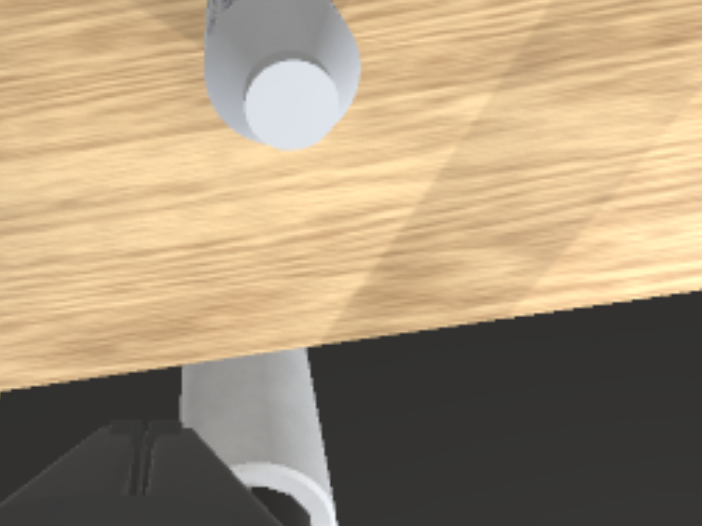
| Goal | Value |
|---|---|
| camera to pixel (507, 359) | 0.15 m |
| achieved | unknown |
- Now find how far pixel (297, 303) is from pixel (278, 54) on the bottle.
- 0.207 m
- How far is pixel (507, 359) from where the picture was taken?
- 1.044 m
